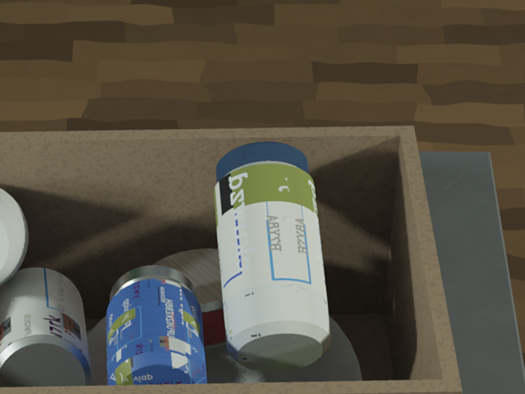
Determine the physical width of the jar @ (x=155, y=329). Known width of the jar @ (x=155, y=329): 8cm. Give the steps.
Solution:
True span ≈ 8.0 cm (your figure)
So the width is 8.0 cm.
